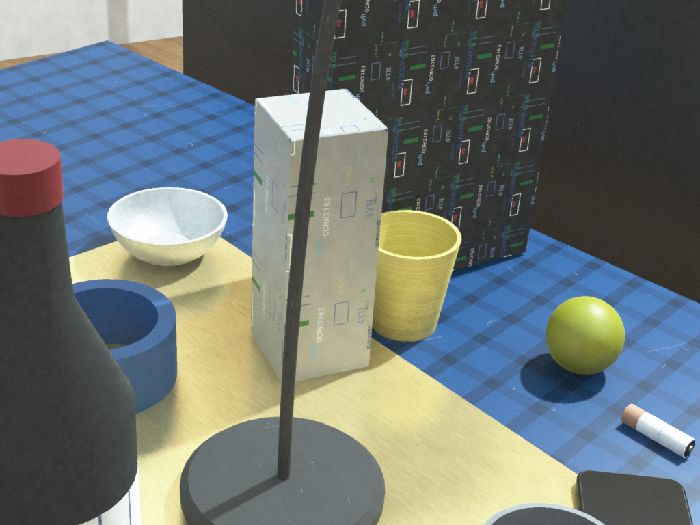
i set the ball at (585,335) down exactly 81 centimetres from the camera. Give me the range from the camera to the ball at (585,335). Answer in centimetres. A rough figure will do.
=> 81 centimetres from the camera.
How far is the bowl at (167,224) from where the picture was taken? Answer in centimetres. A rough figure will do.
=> 98 centimetres.
